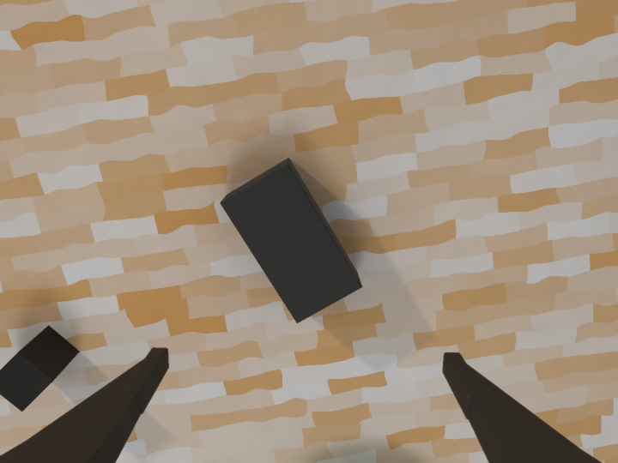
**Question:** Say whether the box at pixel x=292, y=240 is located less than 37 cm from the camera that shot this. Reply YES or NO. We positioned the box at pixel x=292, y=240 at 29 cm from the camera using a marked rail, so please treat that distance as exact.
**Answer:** YES

